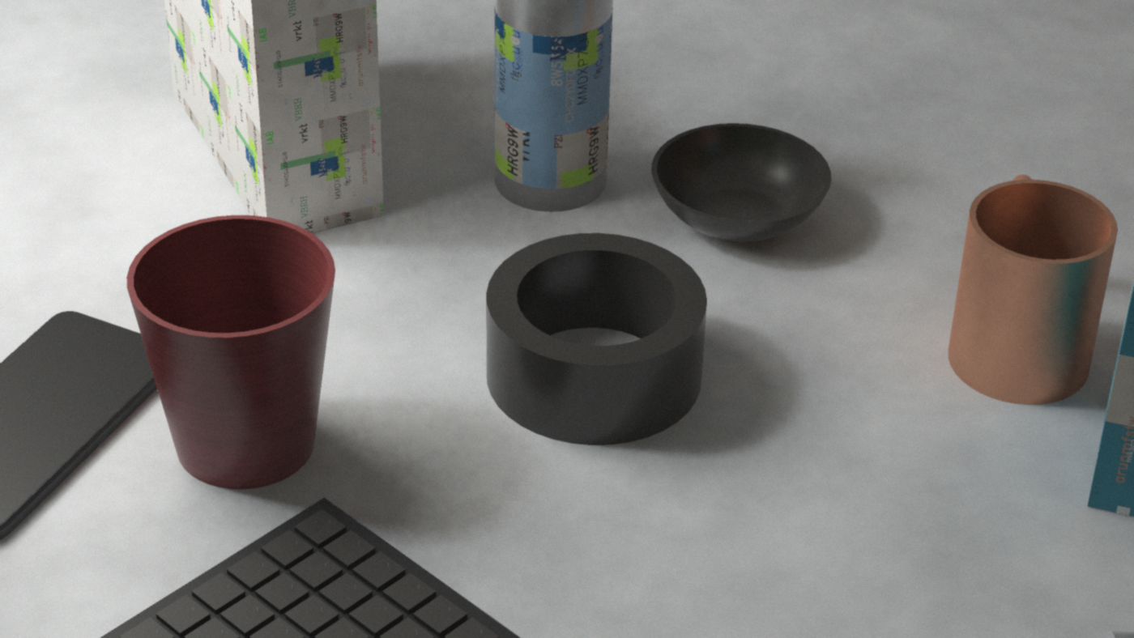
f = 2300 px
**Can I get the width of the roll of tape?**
Close to 0.102 meters.

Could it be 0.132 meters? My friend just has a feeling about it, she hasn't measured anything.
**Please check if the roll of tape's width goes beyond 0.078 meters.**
yes

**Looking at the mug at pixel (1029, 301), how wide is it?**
I'd estimate 0.068 meters.

